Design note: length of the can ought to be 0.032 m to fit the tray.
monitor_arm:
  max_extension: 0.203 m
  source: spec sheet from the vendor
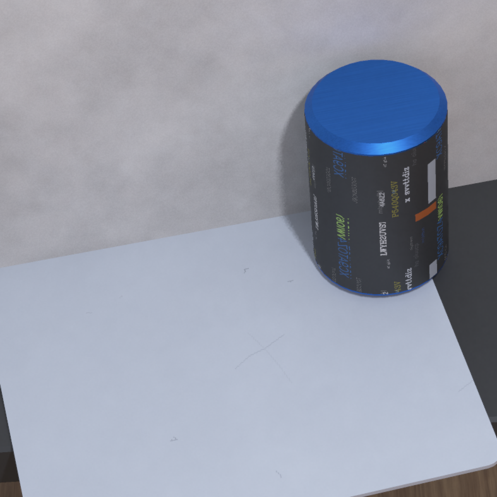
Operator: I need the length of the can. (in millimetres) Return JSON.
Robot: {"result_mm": 126}
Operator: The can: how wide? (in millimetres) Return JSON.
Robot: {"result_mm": 73}
